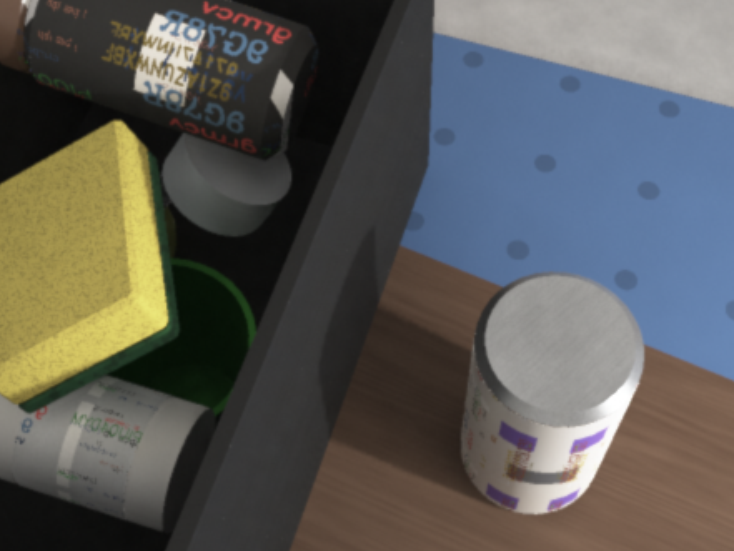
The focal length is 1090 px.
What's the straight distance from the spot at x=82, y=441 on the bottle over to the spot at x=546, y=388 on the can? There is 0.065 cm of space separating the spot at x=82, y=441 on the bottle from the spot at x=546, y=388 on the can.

0.065 cm can't be right. It looks like about 17 cm.

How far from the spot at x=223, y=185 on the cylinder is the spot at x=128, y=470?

14.1 cm

